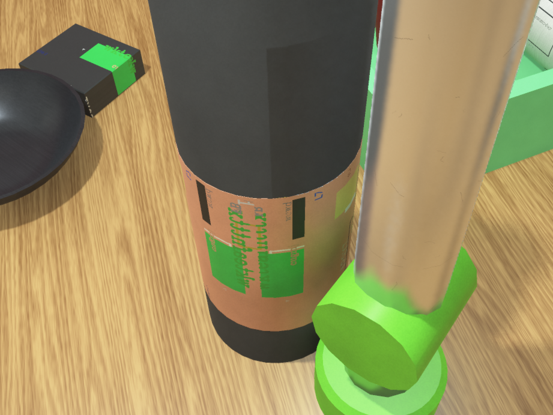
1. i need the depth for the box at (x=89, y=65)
Approximately 537 mm.
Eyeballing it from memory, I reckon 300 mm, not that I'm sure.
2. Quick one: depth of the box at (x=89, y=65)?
Approximately 537 mm.
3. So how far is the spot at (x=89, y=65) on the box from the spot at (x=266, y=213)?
Approximately 327 mm.
